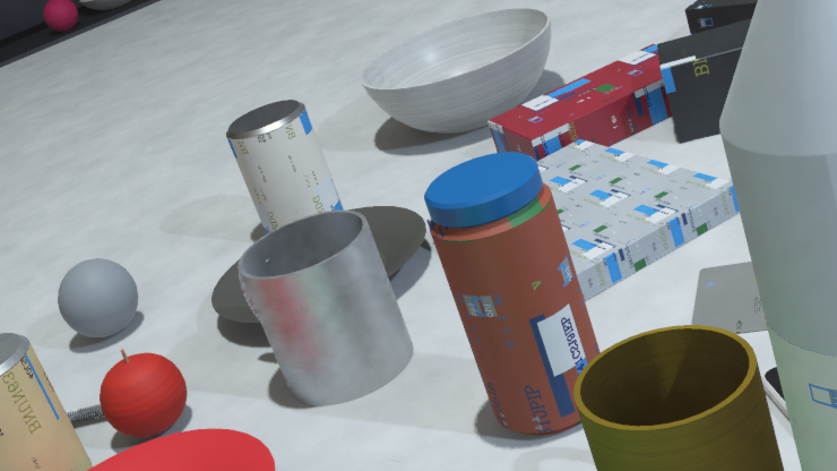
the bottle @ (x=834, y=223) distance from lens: 0.408 m
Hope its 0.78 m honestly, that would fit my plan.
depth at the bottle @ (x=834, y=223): 0.408 m
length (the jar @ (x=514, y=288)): 0.162 m
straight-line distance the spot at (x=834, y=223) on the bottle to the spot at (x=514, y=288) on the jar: 0.283 m
